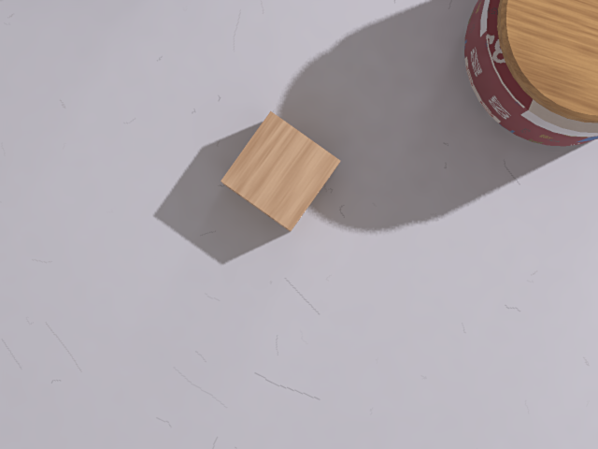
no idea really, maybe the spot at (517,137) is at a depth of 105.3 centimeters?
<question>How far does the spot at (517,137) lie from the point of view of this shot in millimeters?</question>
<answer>813 millimetres.</answer>
